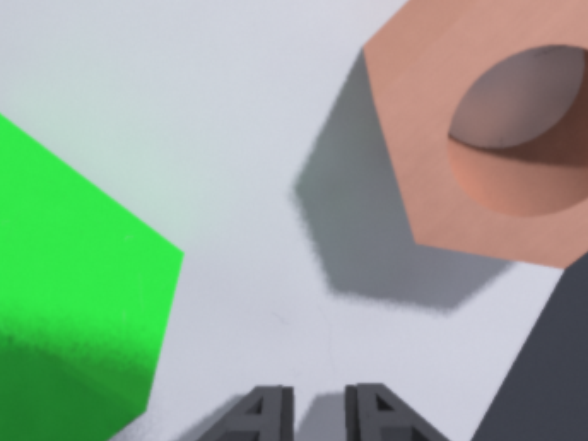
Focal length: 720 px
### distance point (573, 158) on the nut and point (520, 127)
1.2 cm

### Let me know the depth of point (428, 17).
8.9 cm

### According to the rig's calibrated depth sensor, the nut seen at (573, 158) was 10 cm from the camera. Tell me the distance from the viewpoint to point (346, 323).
13.1 cm

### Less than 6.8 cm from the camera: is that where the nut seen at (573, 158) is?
nope

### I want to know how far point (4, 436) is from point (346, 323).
5.9 cm

